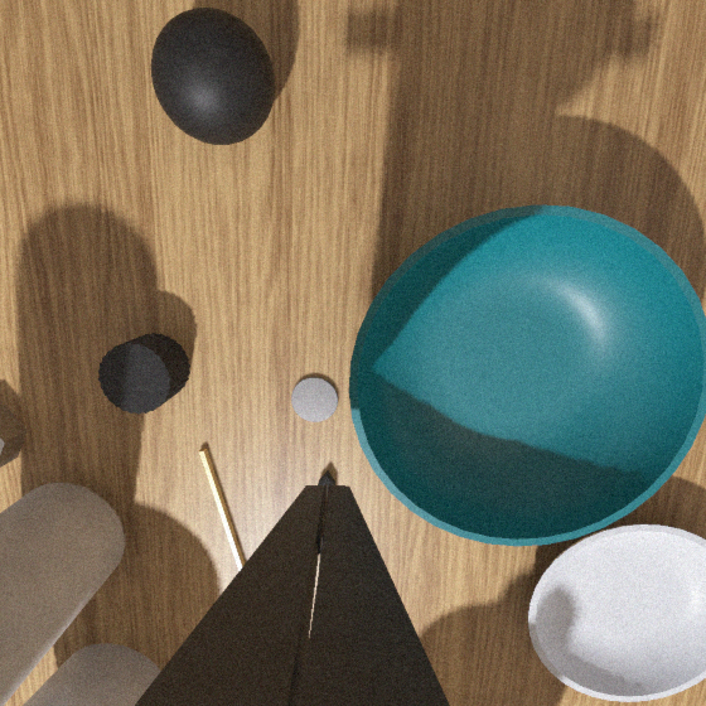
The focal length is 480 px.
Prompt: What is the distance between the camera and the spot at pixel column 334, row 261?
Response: 19 centimeters

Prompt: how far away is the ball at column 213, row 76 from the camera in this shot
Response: 14 centimeters

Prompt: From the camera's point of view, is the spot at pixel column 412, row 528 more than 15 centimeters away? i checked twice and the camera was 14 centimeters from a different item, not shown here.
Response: Yes

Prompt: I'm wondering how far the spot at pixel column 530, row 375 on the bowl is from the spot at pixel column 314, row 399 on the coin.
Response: 9 centimeters

